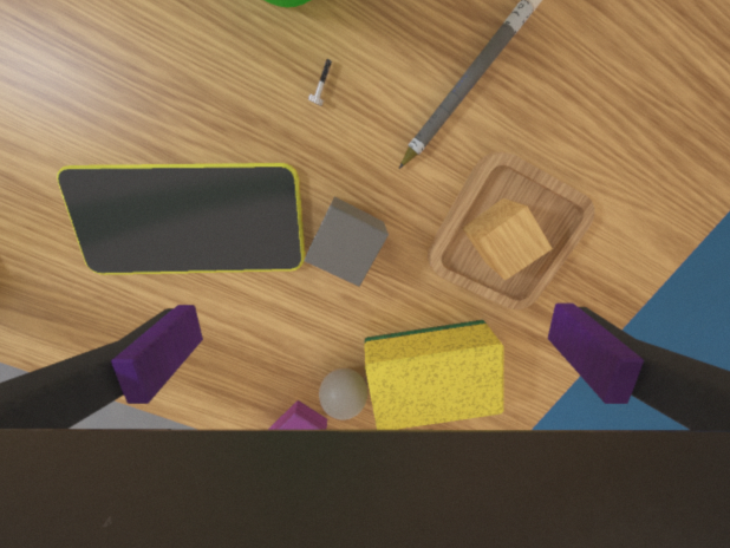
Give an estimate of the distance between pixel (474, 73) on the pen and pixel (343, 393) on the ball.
23.5 cm
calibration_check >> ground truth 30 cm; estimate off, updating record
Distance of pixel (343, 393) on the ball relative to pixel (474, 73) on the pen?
30 cm
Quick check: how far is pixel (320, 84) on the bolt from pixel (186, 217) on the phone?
16.1 cm
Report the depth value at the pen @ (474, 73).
25.5 cm
